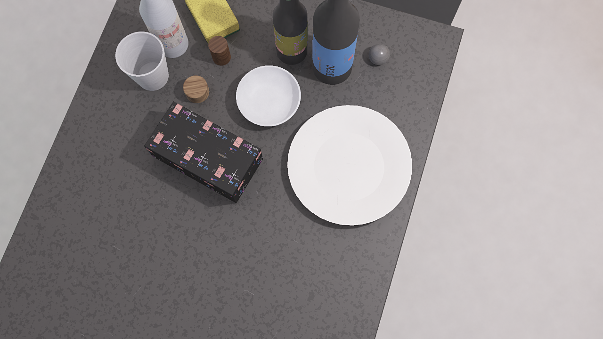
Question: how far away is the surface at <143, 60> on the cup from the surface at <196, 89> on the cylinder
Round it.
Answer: I'd say 0.12 meters.

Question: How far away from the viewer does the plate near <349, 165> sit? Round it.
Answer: 1.17 meters, roughly.

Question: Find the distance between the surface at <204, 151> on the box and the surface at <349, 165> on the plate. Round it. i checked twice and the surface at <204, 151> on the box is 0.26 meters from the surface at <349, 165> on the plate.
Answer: 0.26 meters

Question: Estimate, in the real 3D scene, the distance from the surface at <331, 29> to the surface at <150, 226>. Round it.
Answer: Straight line: 0.47 meters.

